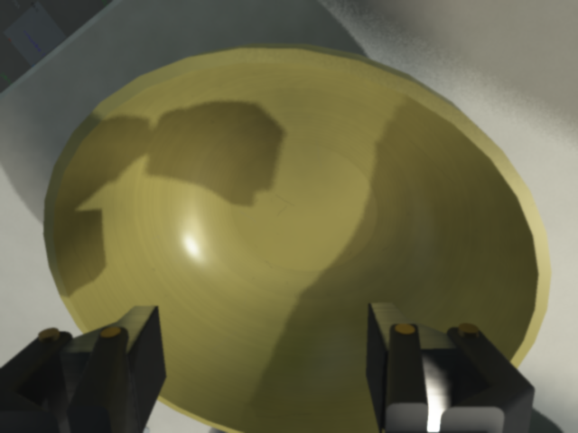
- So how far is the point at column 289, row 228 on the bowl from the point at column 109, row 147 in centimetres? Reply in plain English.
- Roughly 7.5 cm in a straight line.
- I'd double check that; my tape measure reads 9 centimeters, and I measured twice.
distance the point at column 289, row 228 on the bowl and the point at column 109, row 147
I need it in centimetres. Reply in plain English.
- It comes to 9 cm.
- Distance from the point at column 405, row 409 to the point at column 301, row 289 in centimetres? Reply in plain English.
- It comes to 13.5 cm.
